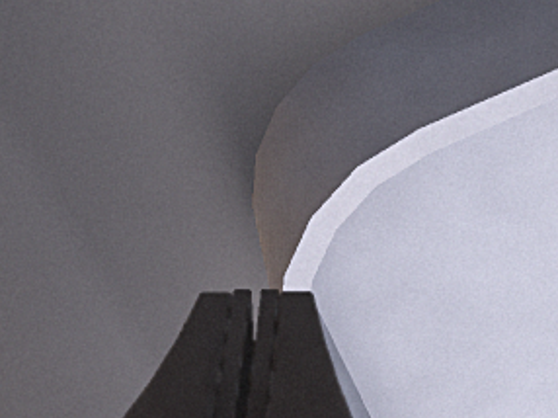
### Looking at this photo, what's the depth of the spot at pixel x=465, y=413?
32 cm.

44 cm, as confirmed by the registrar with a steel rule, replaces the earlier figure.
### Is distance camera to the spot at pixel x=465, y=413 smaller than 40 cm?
No.

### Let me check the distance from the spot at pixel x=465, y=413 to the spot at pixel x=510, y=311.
5 cm.

